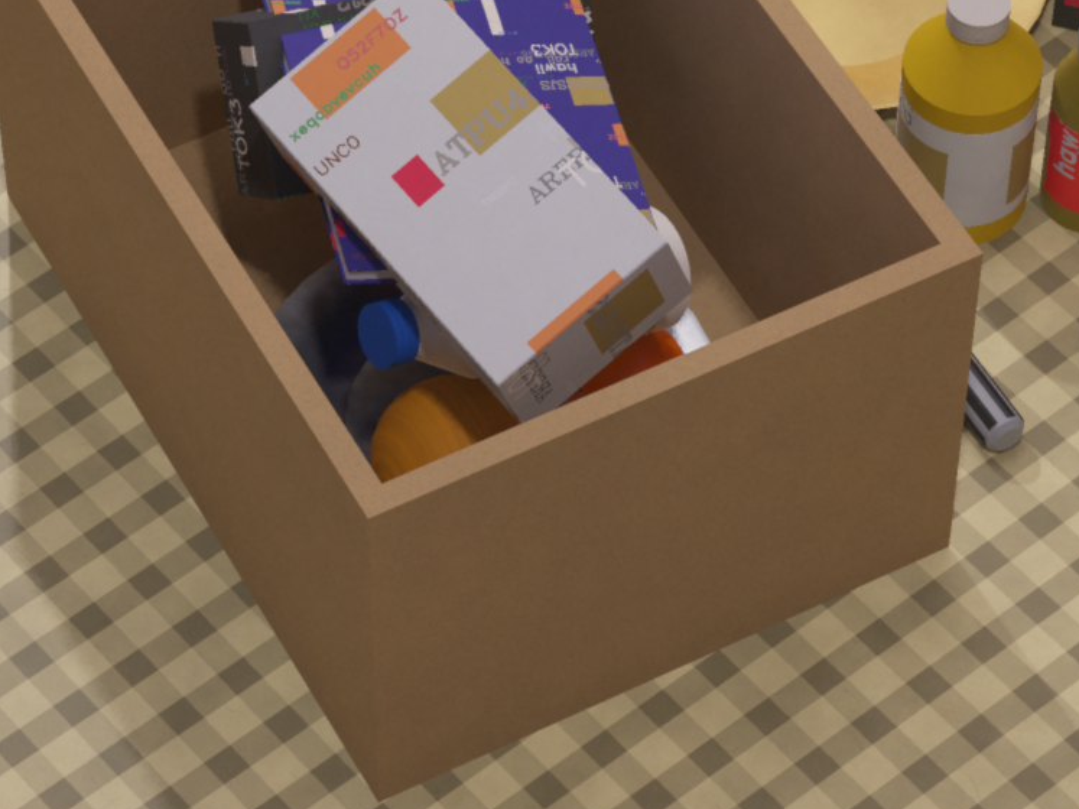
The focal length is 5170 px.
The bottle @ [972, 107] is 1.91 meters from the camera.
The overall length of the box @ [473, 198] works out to 0.15 meters.
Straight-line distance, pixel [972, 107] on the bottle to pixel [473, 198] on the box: 0.24 meters.
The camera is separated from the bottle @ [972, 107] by 1.91 meters.
